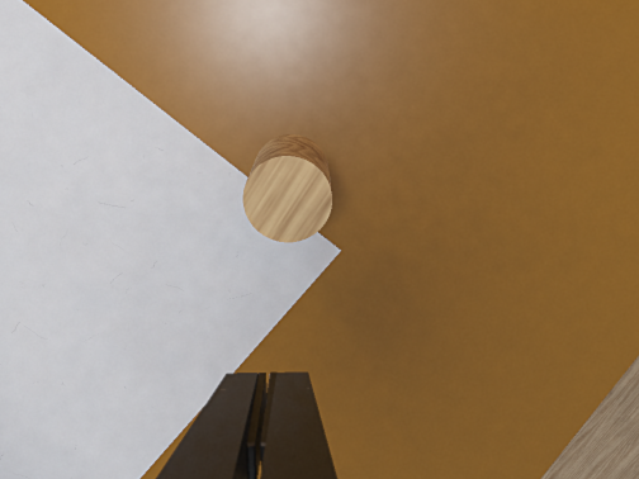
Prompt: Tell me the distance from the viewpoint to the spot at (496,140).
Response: 34 cm

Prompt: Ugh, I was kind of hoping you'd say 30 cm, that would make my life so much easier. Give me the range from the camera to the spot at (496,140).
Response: 34 cm

